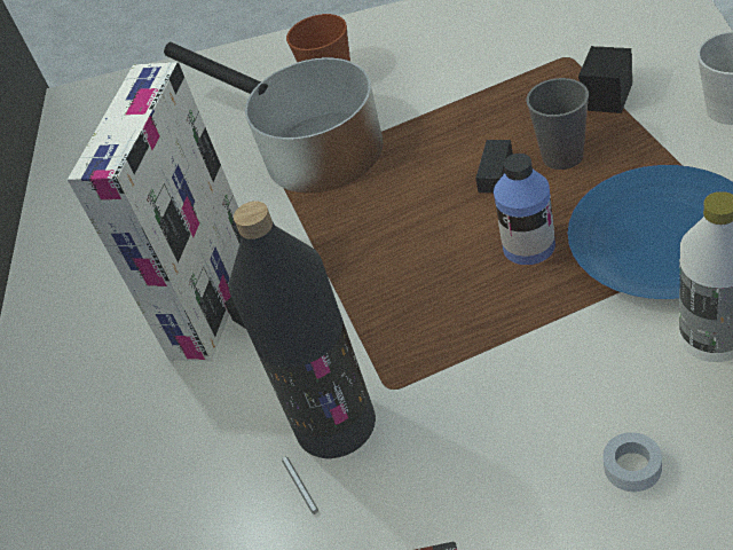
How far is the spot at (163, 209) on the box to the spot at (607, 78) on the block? ~23.4 in
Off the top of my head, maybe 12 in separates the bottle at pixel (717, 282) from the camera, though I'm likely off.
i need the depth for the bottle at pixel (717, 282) Its depth is about 37.2 in.
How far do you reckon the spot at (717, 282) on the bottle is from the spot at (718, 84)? I get 14.6 in.
